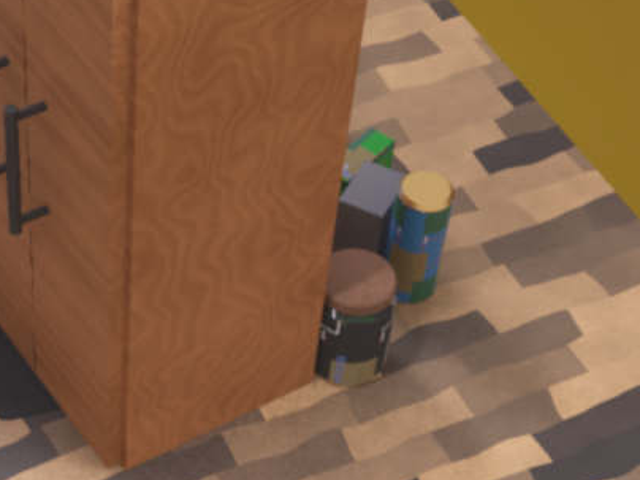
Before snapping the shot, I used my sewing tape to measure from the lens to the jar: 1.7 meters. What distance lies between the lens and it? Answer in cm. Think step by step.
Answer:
Depth = 170.0 cm (your figure)
Answer: 170.0 cm
